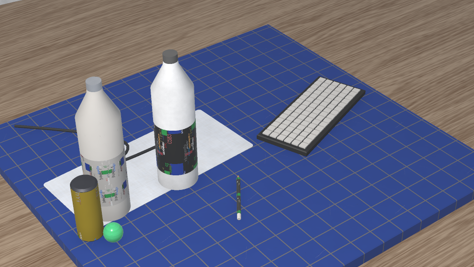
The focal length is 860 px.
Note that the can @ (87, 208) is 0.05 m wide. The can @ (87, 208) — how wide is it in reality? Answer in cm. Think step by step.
Physical size = 5.0 cm (given)
So the width is 5.0 cm.
